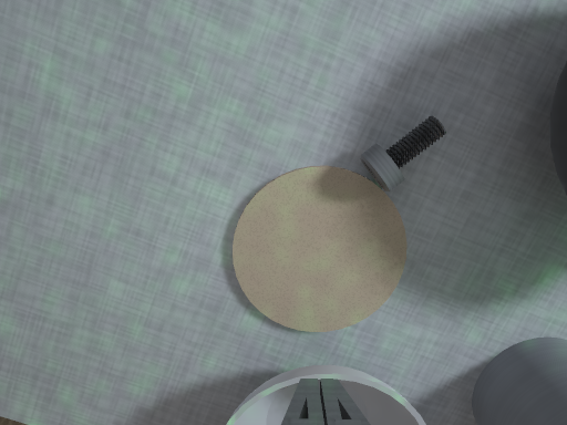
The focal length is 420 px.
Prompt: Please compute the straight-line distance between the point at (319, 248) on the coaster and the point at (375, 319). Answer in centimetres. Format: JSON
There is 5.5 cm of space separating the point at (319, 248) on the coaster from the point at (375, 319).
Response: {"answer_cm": 5.5}

